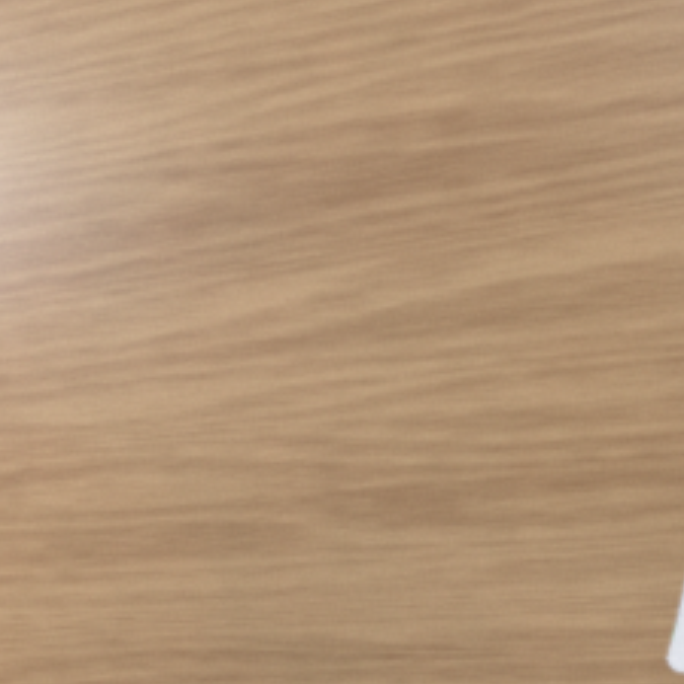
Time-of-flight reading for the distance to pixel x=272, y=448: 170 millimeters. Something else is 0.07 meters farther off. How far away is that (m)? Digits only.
0.24
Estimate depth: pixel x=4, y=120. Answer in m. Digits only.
0.179
